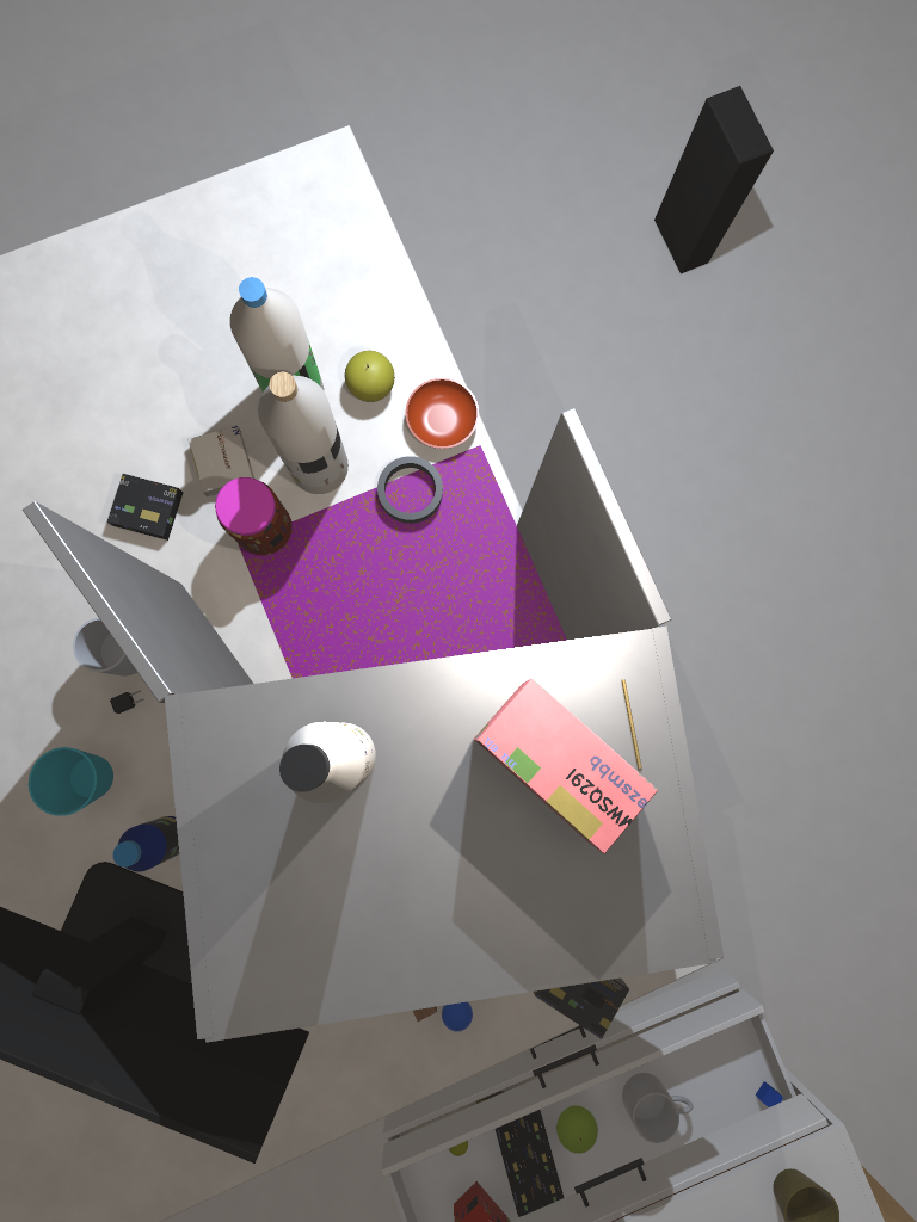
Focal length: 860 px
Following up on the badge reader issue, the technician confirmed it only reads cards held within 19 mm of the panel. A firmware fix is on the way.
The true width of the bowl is 108 mm.
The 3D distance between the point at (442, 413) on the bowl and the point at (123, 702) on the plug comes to 629 mm.
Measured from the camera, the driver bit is 784 mm away.
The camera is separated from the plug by 1222 mm.
